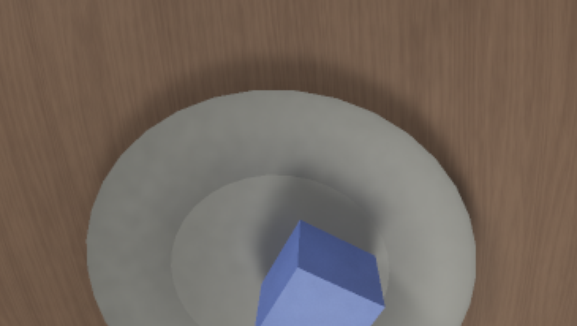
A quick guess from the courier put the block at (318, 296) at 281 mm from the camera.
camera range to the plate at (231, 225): 246 mm.
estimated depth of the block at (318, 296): 209 mm.
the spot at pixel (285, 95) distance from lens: 211 mm.
